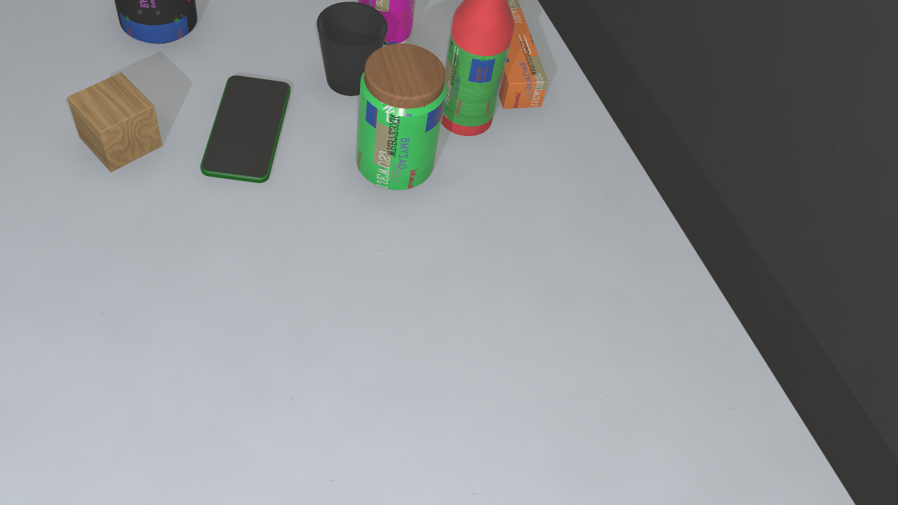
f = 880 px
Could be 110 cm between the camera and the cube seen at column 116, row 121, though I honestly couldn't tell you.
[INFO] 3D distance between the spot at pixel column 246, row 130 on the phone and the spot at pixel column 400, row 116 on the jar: 19 cm
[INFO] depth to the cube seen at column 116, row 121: 83 cm
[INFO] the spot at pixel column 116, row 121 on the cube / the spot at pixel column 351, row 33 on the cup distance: 27 cm
